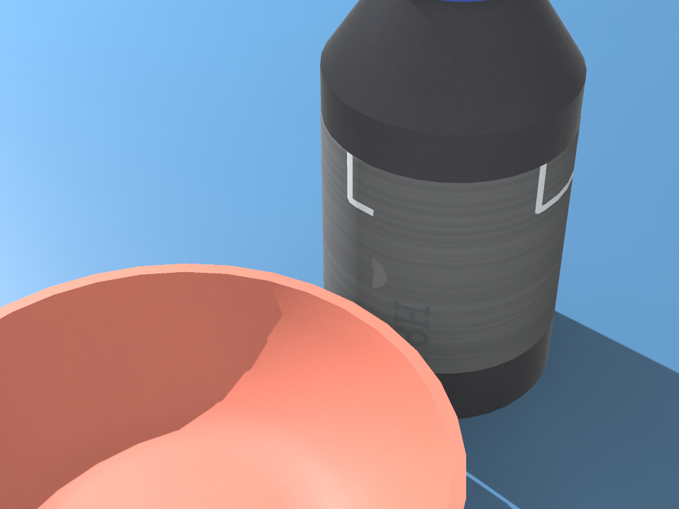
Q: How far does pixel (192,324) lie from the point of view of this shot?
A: About 289 mm.
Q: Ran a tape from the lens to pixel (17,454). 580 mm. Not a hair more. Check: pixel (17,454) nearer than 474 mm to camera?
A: No.
